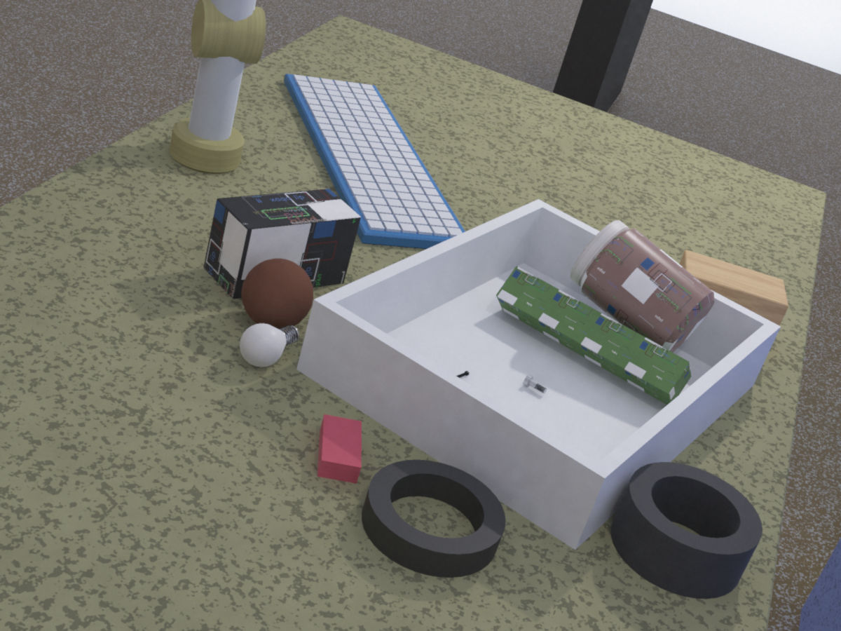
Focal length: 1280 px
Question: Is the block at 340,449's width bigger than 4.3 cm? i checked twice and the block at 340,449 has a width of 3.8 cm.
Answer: no

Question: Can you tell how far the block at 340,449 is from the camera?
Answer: 113.5 cm

